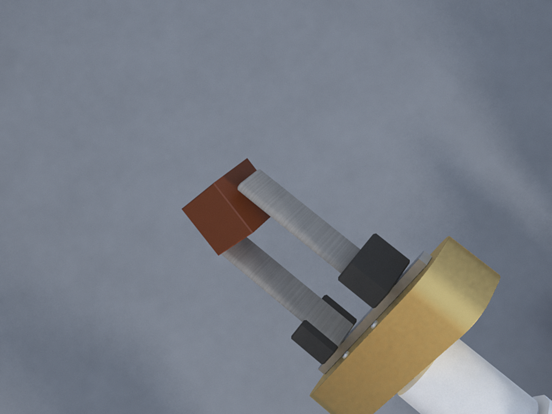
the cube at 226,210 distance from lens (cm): 37.7
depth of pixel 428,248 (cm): 77
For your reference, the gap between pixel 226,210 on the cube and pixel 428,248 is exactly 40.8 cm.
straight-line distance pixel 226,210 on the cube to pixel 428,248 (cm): 40.8
